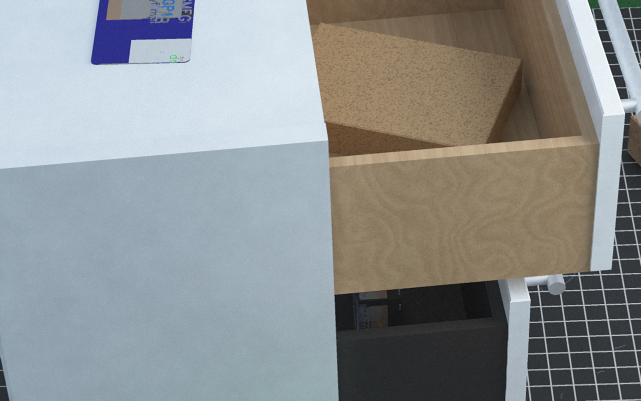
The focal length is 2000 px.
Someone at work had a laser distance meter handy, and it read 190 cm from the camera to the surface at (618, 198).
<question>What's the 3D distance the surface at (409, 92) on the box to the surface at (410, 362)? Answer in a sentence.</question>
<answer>The direct distance between the surface at (409, 92) on the box and the surface at (410, 362) works out to 22.7 cm.</answer>
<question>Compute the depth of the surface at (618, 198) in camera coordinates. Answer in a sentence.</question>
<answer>In camera coordinates, the surface at (618, 198) has a depth of 190 cm.</answer>
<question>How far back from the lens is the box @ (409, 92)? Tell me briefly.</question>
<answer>The camera is separated from the box @ (409, 92) by 165.3 cm.</answer>
